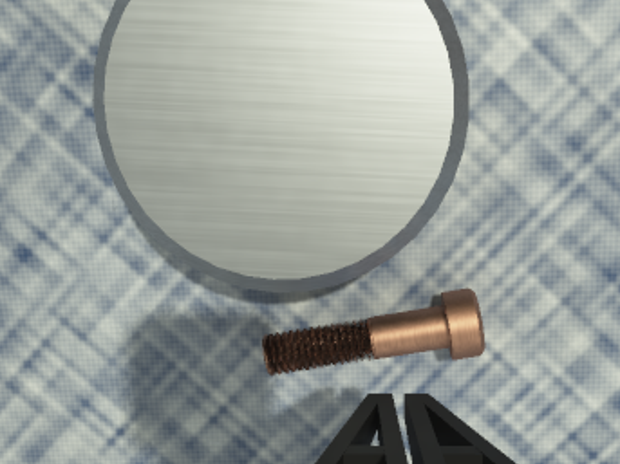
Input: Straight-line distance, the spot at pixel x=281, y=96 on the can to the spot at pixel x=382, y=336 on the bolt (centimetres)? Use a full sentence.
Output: The Euclidean distance from the spot at pixel x=281, y=96 on the can to the spot at pixel x=382, y=336 on the bolt measures 6.8 cm.
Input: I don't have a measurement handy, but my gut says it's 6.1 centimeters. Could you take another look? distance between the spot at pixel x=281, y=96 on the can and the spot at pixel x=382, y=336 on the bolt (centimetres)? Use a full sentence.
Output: A string stretched from the spot at pixel x=281, y=96 on the can to the spot at pixel x=382, y=336 on the bolt would measure 6.8 cm.
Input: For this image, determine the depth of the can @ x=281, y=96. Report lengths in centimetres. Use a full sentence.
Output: In camera coordinates, the can @ x=281, y=96 has a depth of 15.9 cm.
